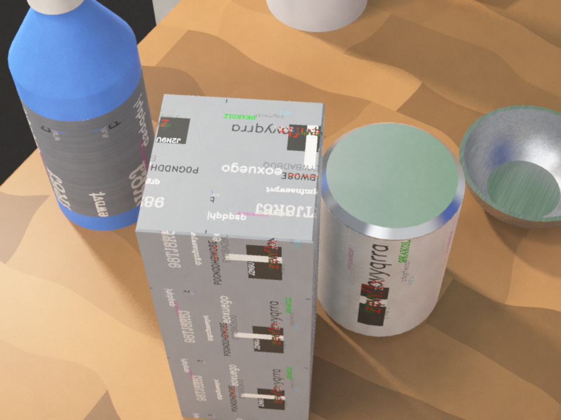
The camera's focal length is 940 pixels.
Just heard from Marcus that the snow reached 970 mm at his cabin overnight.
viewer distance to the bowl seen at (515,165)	605 mm
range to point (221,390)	479 mm
